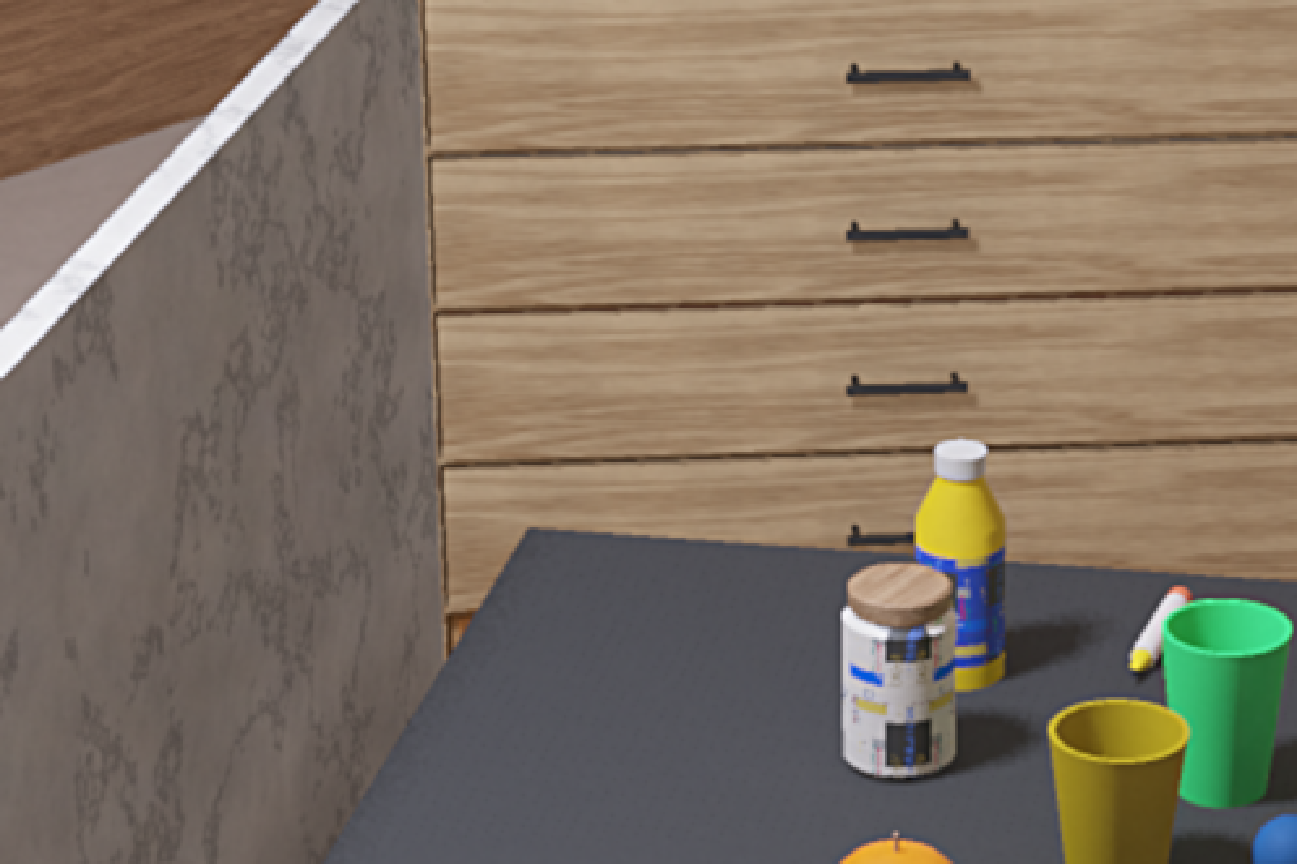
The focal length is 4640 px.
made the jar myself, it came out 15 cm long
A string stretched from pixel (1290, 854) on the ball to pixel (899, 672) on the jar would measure 32 cm.
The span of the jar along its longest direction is 15 cm.
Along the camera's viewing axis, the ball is 309 cm out.
